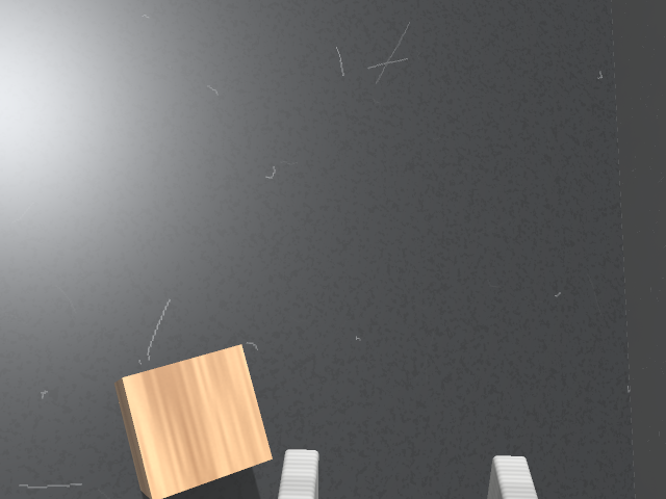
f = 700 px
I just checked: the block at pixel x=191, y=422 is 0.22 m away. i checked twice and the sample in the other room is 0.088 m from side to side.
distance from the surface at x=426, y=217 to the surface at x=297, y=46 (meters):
0.09
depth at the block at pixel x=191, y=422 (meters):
0.22
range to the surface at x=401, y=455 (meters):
0.28
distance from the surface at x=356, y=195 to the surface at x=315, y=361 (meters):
0.07
